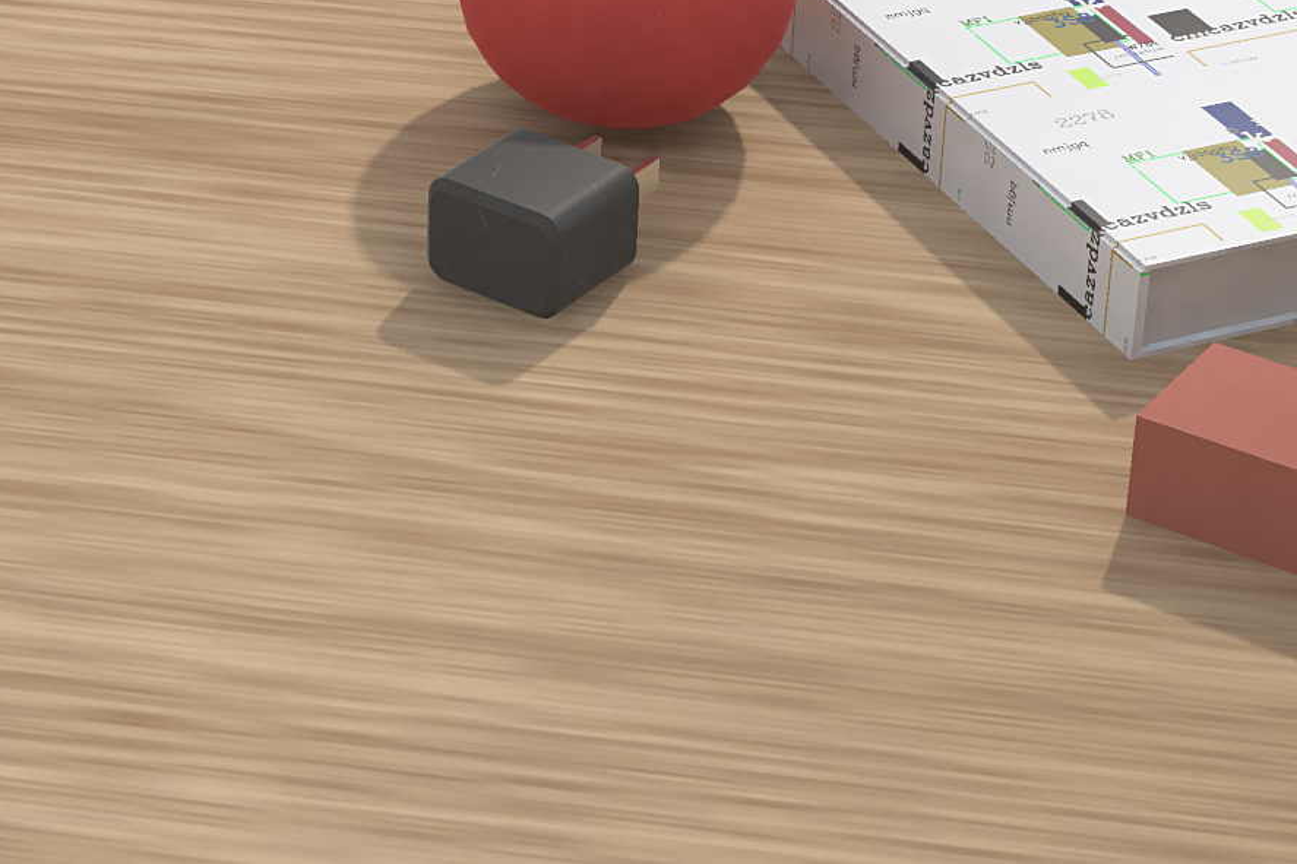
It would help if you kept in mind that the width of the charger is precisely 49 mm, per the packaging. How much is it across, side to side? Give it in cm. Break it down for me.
True size ≈ 4.9 cm (given)
So the width is 4.9 cm.
